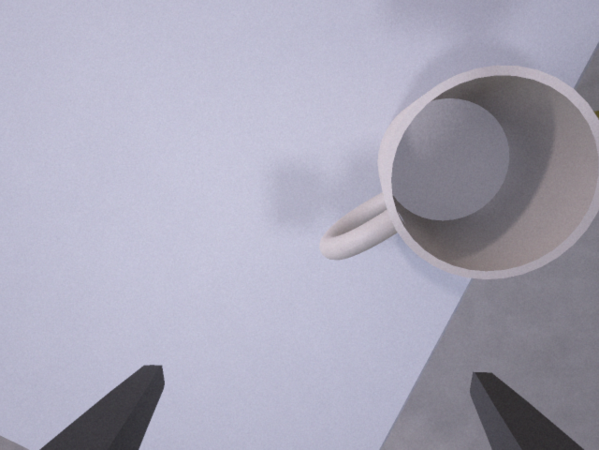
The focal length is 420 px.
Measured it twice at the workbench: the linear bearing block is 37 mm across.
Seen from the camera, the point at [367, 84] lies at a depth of 229 mm.
